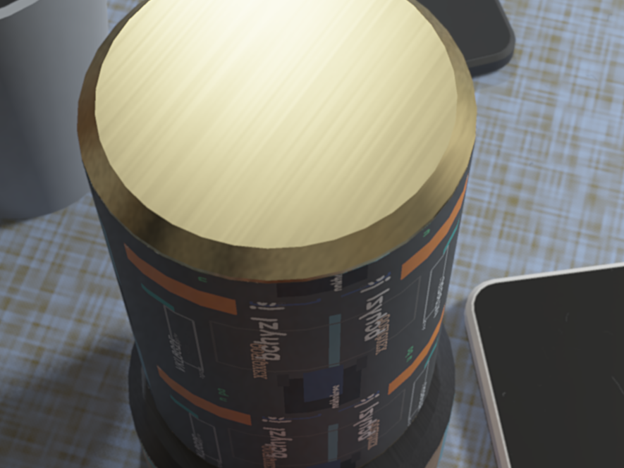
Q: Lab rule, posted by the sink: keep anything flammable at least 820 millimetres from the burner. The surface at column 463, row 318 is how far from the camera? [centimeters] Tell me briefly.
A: 36.8 cm from the camera.
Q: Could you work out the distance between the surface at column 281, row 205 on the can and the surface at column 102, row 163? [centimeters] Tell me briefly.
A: roughly 3.3 cm
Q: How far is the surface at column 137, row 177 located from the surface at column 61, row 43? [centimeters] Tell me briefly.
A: 11.2 cm or so.
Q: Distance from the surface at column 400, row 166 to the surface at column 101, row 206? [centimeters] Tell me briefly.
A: roughly 5.4 cm
